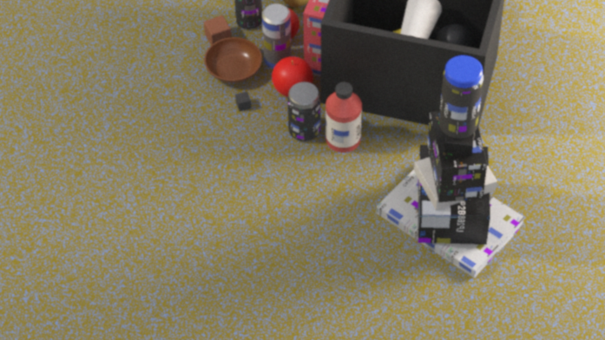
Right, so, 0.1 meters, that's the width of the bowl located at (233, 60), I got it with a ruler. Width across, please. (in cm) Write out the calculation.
True size ≈ 10.0 cm, as given
Answer: 10.0 cm
